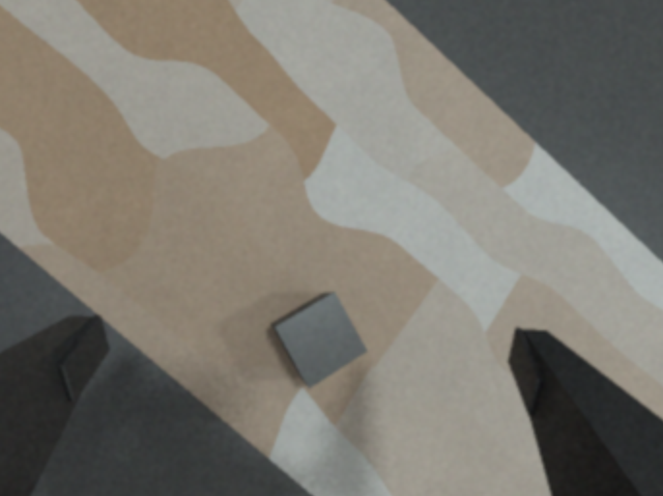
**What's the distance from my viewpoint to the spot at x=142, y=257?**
Roughly 23.2 cm

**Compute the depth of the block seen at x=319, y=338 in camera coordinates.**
Roughly 21.4 cm

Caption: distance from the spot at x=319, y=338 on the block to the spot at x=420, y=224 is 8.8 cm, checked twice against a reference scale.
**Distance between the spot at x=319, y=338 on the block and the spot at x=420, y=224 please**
8.8 cm

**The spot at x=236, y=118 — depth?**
Roughly 24.8 cm

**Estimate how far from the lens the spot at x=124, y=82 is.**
Roughly 24 cm

